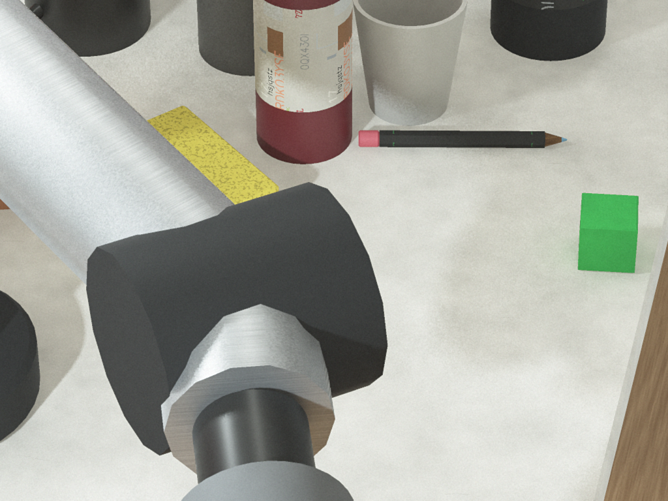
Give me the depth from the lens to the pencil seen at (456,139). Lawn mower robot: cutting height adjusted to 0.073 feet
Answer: About 5.9 feet
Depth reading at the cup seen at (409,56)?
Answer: About 5.9 feet
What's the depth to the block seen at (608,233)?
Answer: About 5.6 feet
